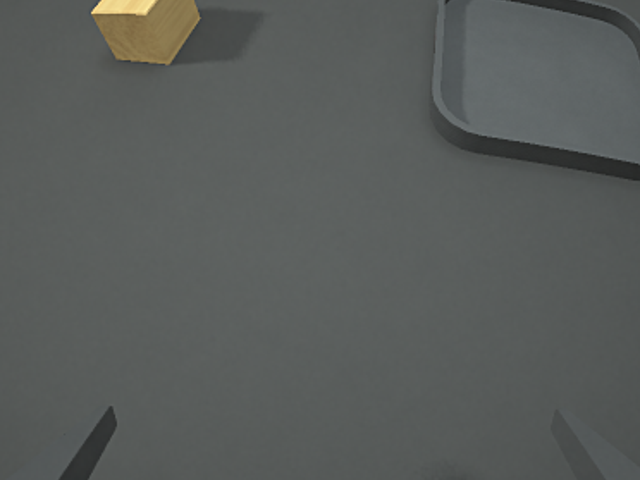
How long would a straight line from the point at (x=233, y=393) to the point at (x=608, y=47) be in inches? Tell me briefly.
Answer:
Close to 10.9 in.
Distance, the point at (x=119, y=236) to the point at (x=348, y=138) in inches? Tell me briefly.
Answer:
That's roughly 4.7 in.
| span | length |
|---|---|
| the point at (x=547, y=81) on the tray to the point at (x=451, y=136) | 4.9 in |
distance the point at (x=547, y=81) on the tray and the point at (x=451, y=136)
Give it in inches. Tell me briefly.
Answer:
I get 4.9 in.
